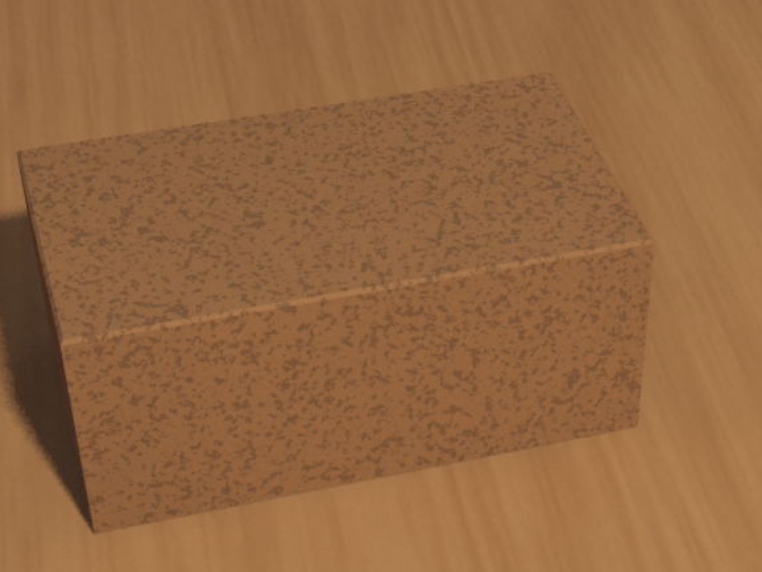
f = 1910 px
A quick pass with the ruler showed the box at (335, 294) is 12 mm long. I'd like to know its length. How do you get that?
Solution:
12 mm can't be right, so I'll go by the picture.
Distance ≈ 38.4 cm
Edges: (53, 342), (644, 228)
Size in pixels = √((644 − 53)² + (342 − 228)²) = 602 px
Real size = distance × size in pixels / focal length = 38.4 × 602 / 1910 = 12.1 cm
